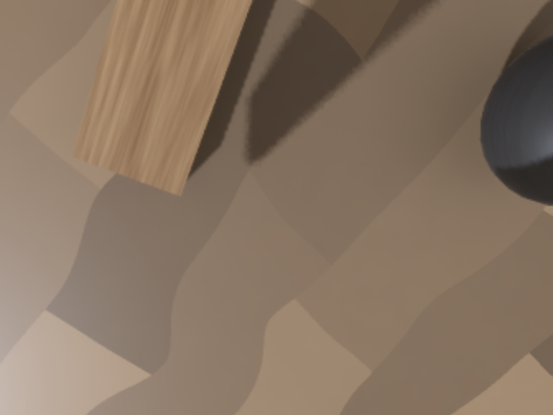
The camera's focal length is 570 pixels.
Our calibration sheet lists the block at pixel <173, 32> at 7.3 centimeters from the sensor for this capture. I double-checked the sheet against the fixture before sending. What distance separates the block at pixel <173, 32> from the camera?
7.3 centimeters
